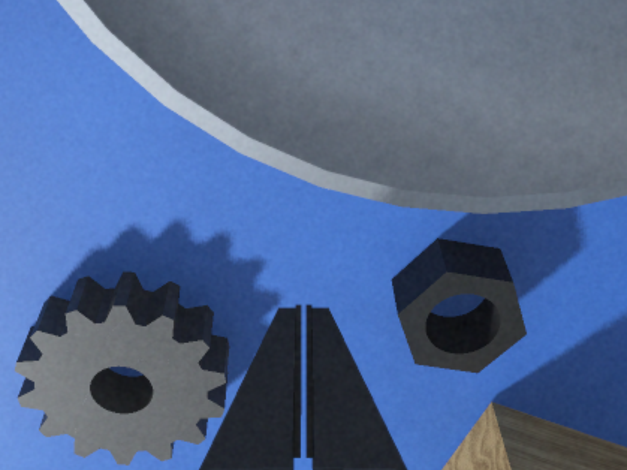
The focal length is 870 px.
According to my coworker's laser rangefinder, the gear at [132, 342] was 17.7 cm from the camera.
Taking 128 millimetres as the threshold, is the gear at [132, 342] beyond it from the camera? Yep
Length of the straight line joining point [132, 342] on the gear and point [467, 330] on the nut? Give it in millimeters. 70 millimetres
